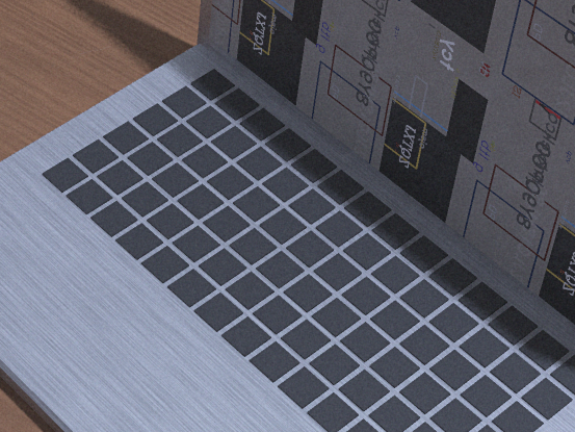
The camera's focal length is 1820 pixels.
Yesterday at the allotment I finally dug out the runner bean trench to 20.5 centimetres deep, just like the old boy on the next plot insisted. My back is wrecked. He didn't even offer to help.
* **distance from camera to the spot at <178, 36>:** 97.2 centimetres
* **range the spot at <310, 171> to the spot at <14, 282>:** 15.5 centimetres
